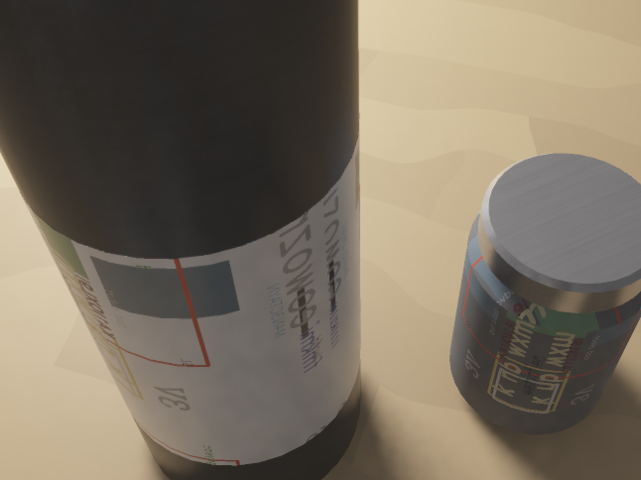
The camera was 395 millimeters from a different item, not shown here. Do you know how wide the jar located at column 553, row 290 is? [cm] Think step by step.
Depth ≈ 26.4 cm
Endpoints: (465, 259), (634, 327)
Size in pixels = √((634 − 465)² + (327 − 259)²) = 182 px
Focal length ≈ 800 px
Real size = depth × size in pixels / focal length = 26.4 × 182 / 800 = 6.0 cm
